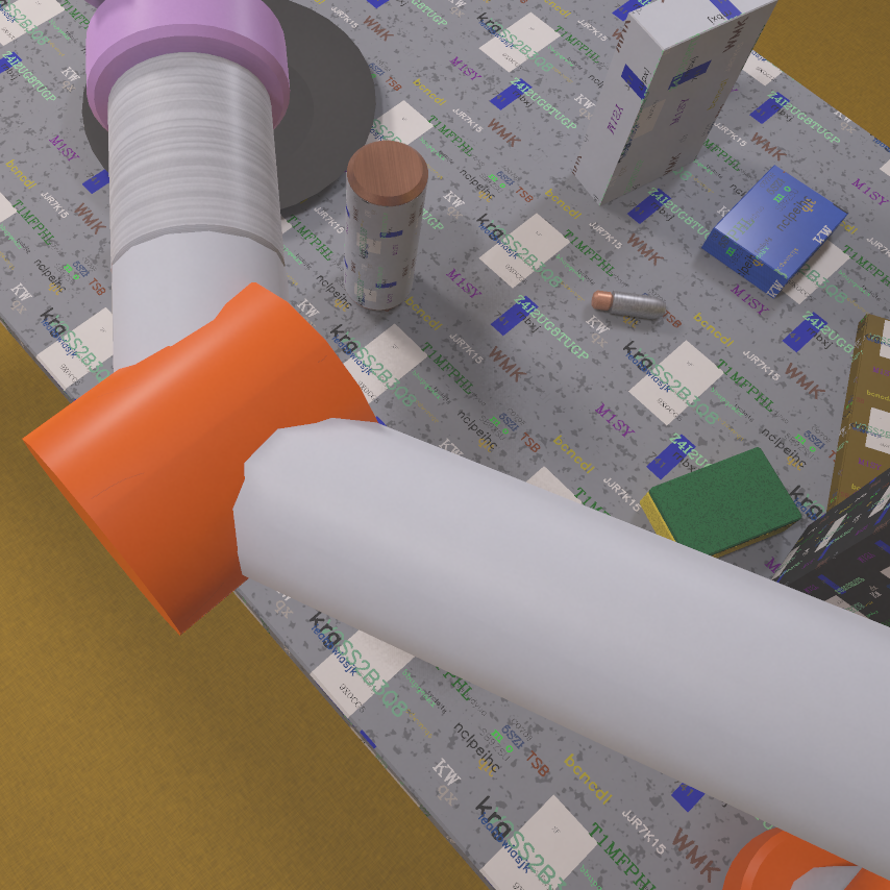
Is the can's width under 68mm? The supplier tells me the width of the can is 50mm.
yes
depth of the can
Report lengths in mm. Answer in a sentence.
The depth of the can is 623mm.
